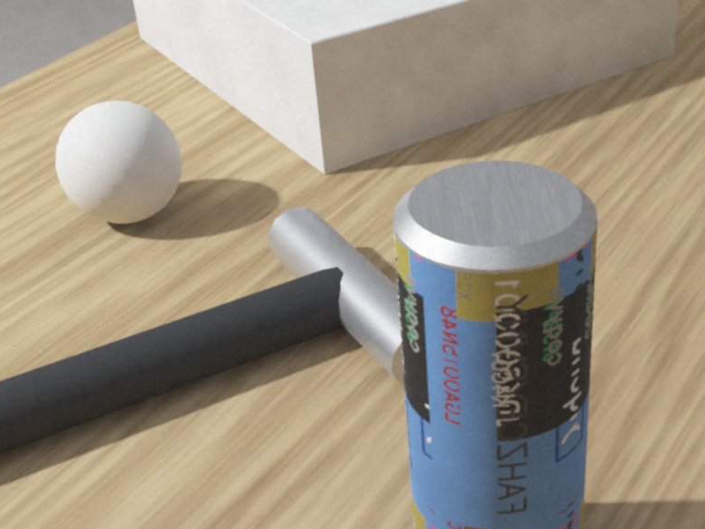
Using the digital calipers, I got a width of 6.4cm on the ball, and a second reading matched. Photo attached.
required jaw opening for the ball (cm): 6.4
